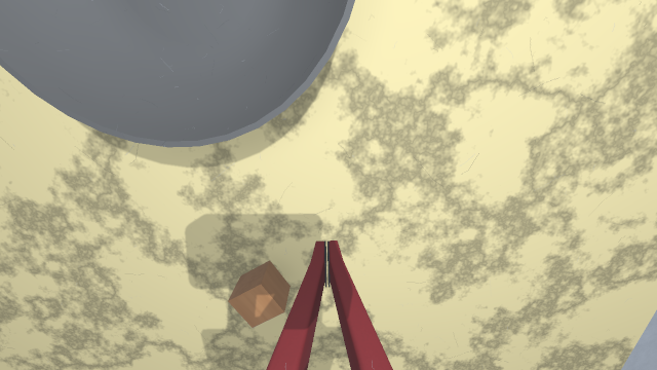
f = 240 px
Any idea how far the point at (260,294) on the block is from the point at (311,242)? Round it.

0.05 meters.

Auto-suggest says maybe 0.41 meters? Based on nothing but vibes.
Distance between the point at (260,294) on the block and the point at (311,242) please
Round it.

0.05 meters.

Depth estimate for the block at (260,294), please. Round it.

0.17 meters.

